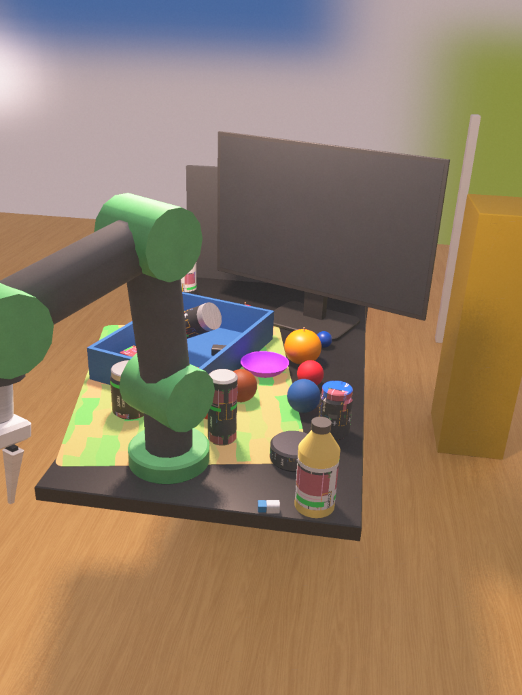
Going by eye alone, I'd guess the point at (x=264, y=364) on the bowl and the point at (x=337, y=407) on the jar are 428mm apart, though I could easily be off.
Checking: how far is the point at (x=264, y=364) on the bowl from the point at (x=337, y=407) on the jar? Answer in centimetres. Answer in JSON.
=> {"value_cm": 33.4}
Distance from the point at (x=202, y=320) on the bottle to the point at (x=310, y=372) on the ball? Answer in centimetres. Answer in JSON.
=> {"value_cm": 25.7}
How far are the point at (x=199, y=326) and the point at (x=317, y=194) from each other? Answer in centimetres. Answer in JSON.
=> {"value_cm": 45.2}
